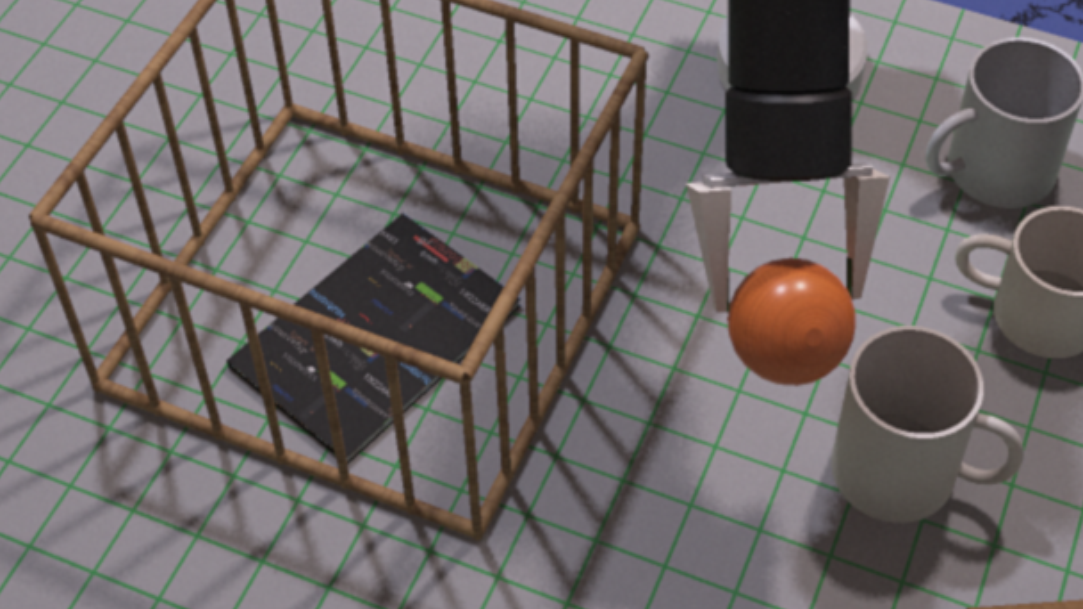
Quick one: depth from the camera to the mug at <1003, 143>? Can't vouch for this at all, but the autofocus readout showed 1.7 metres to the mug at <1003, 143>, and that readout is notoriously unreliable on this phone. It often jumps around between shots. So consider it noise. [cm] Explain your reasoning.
Real size ~ 13.0 cm
Edges: (974, 198), (1050, 45)
Size in pixels = sqrt((1050 - 974)**2 + (198 - 45)**2) = 171 px
Focal length ~ 1800 px
Depth = focal length * real size / size in pixels = 1800 * 13.0 / 171 = 136.8 cm
